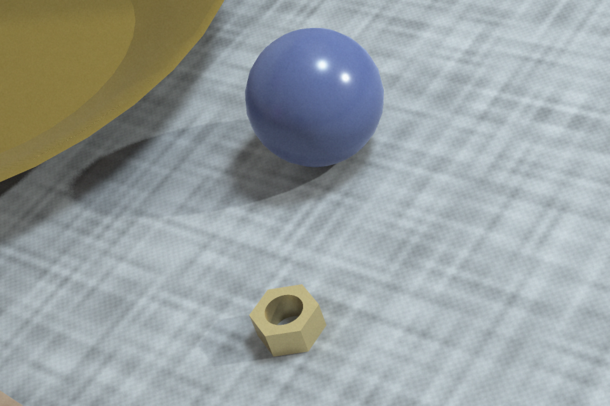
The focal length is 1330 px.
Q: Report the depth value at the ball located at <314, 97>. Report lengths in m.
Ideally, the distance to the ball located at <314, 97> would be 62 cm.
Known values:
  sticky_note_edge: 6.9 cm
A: Somewhere near 0.363 m.
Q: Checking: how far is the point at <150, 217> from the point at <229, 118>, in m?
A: Roughly 0.045 m.
